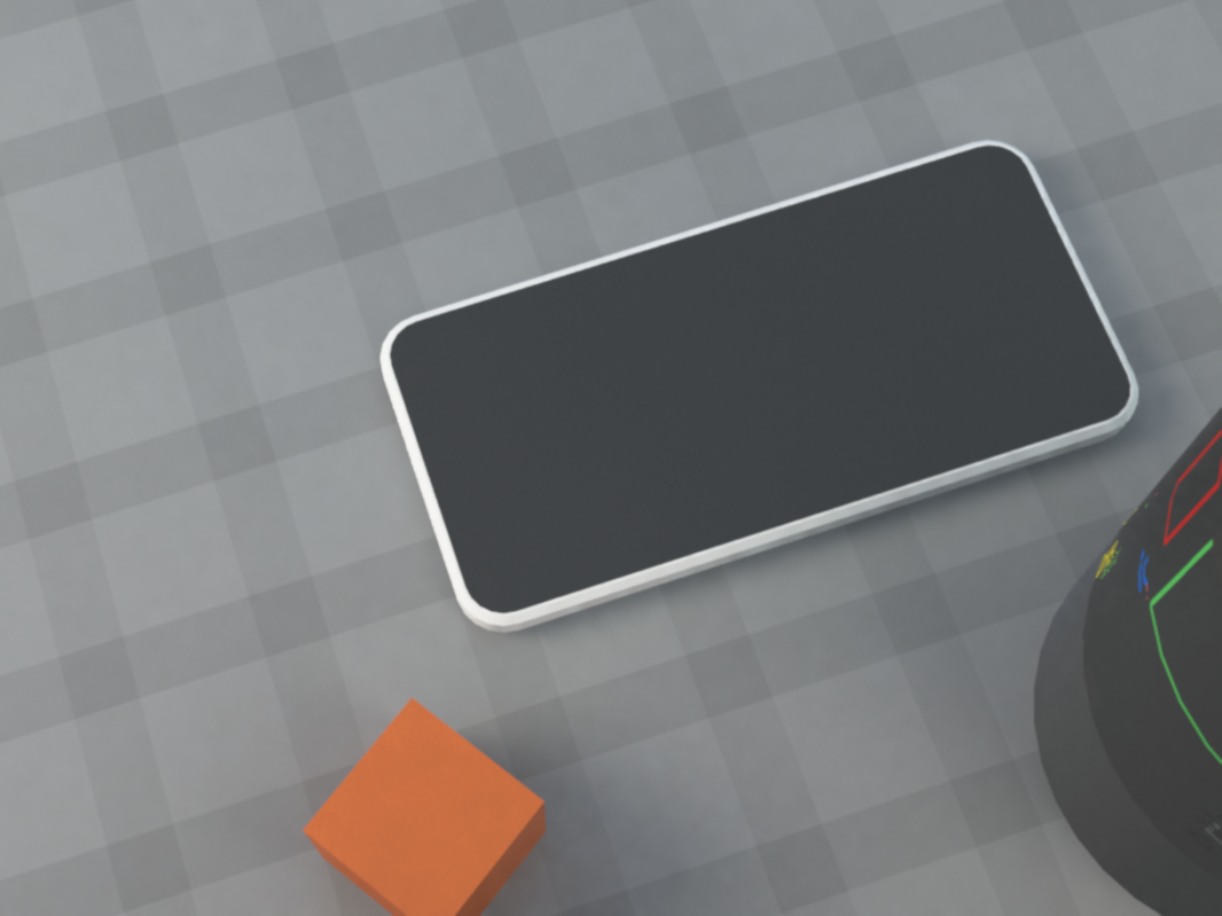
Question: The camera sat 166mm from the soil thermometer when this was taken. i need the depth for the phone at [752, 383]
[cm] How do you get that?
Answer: Actual span ~ 7.1 cm
Endpoints: (709, 225), (810, 534)
Span in the image = sqrt((810 - 709)**2 + (534 - 225)**2) = 325 px
Focal length ~ 1960 px
Depth = focal length * actual span / span in the image = 1960 * 7.1 / 325 = 42.8 cm
